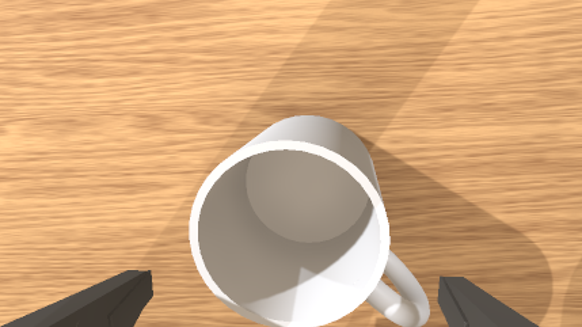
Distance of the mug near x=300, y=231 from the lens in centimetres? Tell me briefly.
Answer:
Approximately 22 cm.
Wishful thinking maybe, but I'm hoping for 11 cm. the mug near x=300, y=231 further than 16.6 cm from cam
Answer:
yep
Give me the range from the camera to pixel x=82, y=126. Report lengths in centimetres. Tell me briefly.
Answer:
Close to 22.8 cm.
